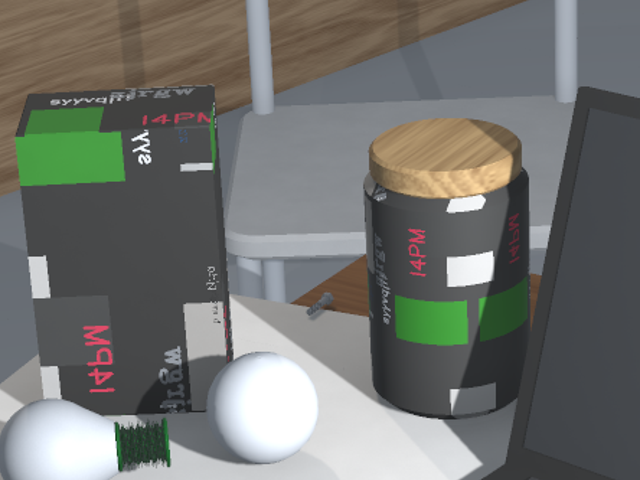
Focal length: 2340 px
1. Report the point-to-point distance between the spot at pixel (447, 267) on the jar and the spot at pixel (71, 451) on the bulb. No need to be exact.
0.21 m
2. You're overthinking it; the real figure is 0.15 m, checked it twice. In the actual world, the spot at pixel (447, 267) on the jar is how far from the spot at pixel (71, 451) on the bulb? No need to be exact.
0.15 m
